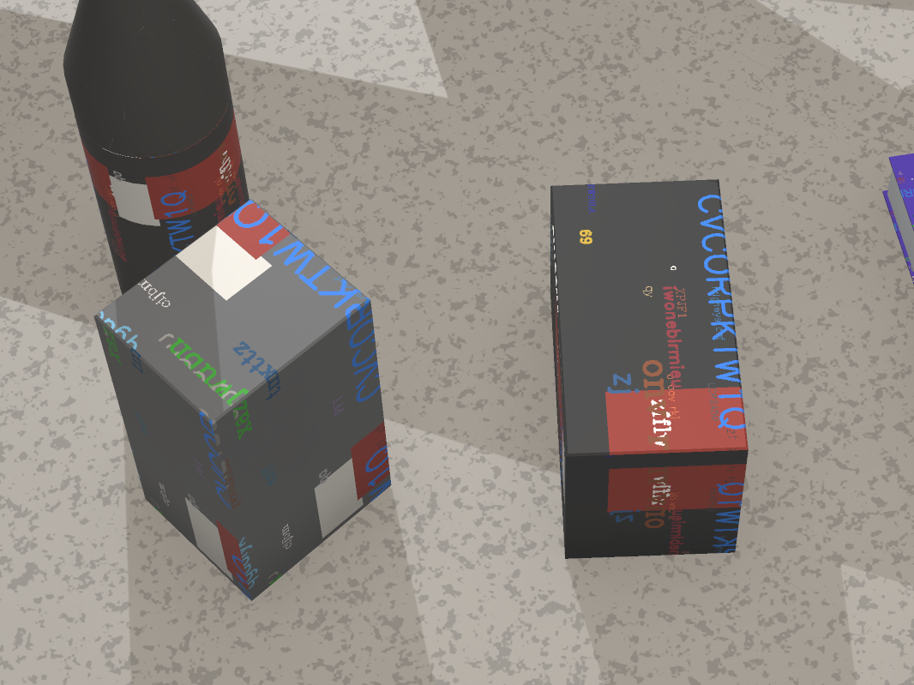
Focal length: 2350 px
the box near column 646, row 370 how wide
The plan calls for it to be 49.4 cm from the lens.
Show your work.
Distance from the camera ≈ 86.7 cm
Edges: (554, 374), (738, 363)
Apparent size = √((738 − 554)² + (374 − 363)²) = 184 px
Actual size = distance from the camera × apparent size ÷ focal length = 86.7 × 184 ÷ 2350 = 6.8 cm
